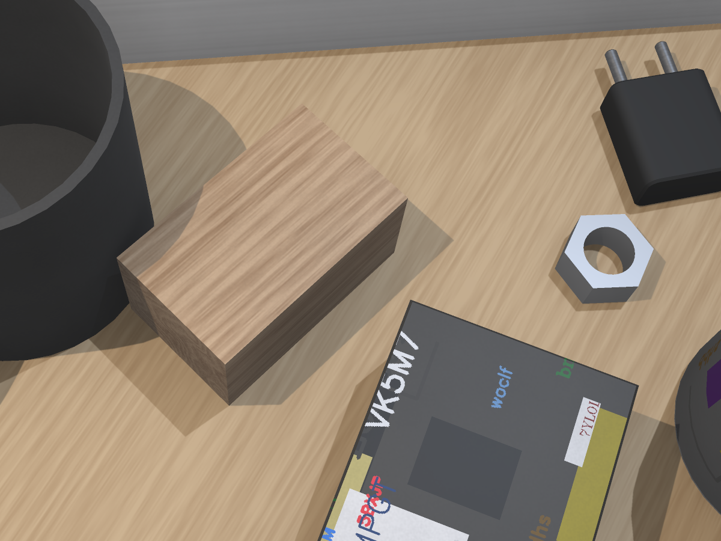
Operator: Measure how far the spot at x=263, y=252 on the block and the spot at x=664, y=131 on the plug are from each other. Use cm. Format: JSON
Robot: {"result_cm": 14.5}
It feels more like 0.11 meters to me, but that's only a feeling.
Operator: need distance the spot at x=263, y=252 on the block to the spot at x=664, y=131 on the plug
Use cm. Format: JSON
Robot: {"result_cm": 14.5}
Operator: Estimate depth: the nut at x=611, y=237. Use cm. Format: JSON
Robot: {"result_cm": 37.8}
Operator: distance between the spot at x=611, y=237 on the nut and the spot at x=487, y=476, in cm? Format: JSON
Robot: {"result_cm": 11.2}
